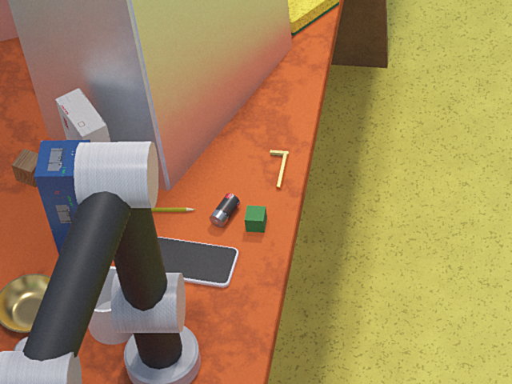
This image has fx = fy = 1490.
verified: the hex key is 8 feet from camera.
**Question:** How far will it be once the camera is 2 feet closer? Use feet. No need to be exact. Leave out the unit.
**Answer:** 6

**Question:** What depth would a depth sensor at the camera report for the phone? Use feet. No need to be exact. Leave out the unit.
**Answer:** 8

